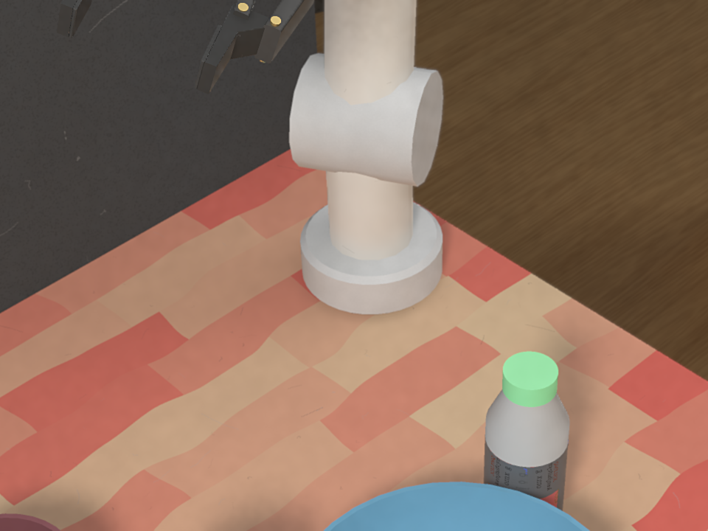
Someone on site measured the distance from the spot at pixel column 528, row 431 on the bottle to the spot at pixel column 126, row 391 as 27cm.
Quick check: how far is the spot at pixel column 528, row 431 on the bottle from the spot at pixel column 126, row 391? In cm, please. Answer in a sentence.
Measured point to point, the spot at pixel column 528, row 431 on the bottle and the spot at pixel column 126, row 391 are 27 centimetres apart.
